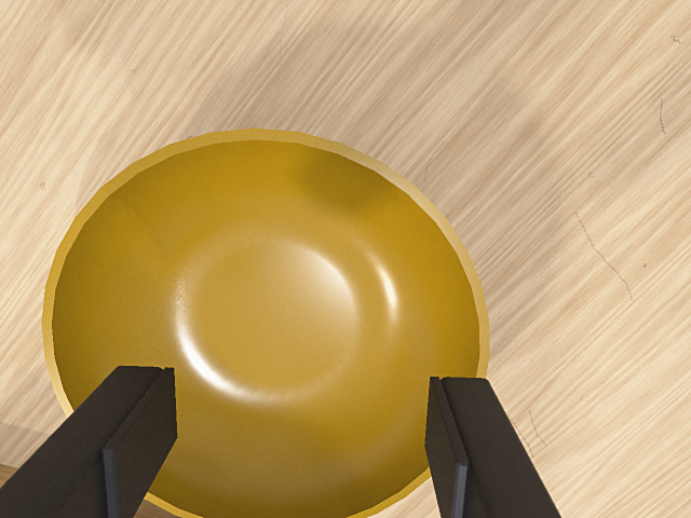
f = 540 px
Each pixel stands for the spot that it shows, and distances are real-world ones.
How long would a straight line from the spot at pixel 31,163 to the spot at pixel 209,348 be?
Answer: ~87 mm
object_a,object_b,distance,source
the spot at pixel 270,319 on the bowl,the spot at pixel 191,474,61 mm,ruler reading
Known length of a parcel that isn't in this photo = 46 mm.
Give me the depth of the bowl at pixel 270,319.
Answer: ~197 mm
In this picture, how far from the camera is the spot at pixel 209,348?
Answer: ~201 mm
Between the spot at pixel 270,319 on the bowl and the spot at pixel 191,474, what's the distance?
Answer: 61 mm
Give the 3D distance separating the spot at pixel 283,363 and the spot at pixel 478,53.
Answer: ~127 mm
